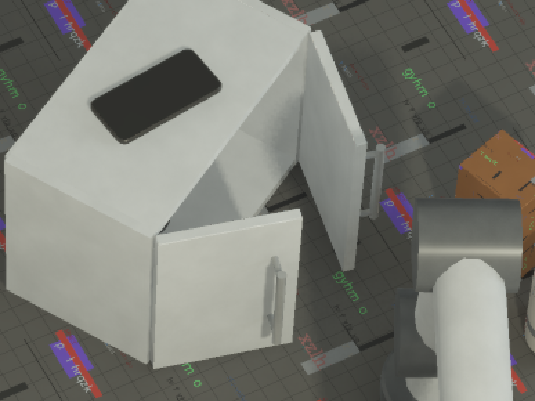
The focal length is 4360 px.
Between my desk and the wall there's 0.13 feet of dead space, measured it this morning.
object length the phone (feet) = 0.5
